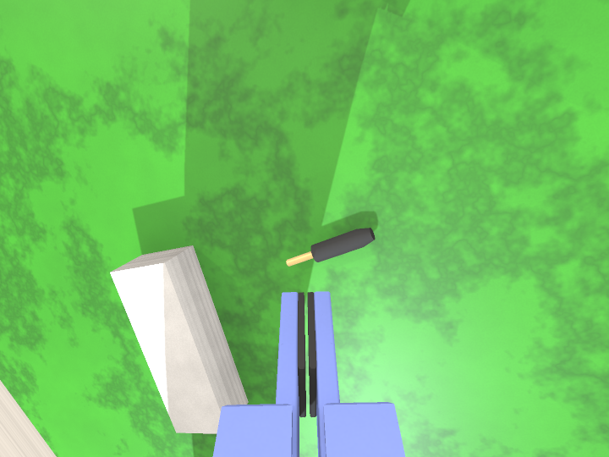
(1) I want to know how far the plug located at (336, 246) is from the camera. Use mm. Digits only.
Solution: 201
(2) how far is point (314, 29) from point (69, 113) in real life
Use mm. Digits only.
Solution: 160
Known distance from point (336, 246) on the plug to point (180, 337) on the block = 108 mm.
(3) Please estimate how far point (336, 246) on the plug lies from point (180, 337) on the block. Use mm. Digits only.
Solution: 108
